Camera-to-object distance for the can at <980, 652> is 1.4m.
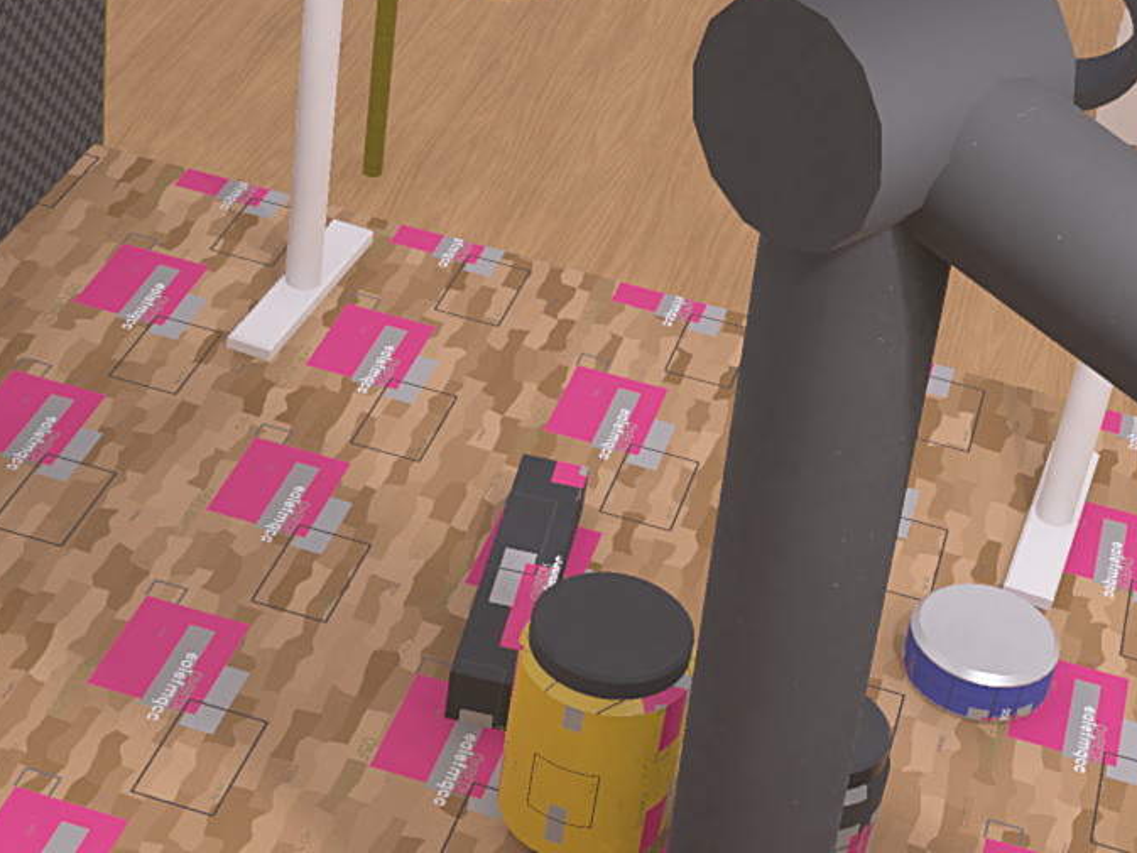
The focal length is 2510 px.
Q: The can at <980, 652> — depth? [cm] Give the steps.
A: Depth = 140.0 cm, as given
So the depth is 140.0 cm.
